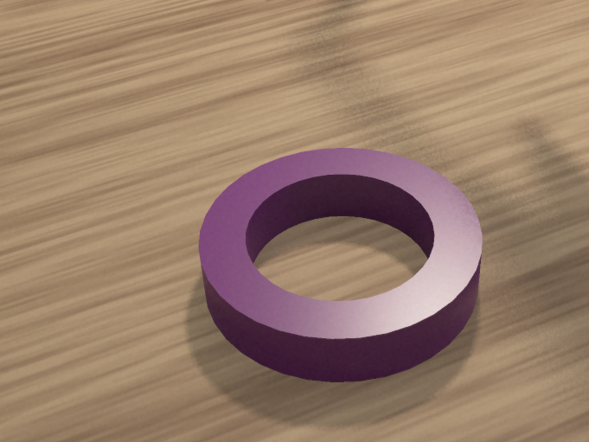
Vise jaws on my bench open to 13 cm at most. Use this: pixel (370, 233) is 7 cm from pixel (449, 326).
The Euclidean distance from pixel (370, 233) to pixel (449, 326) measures 7 cm.
